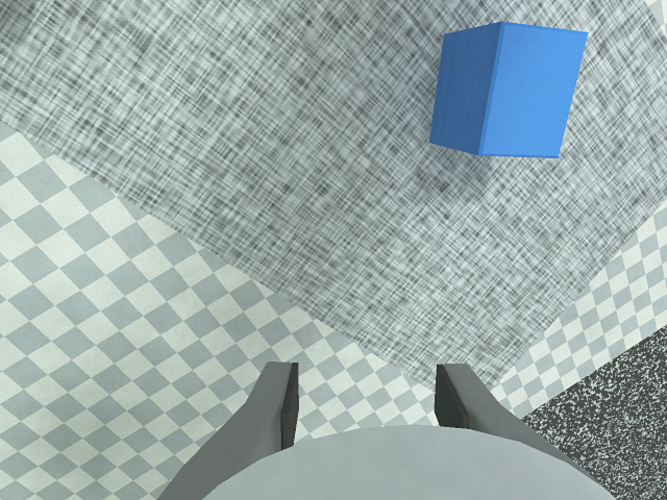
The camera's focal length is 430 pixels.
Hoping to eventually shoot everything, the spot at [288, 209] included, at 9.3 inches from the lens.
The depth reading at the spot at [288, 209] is 9.9 inches.
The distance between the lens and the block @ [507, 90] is 7.9 inches.
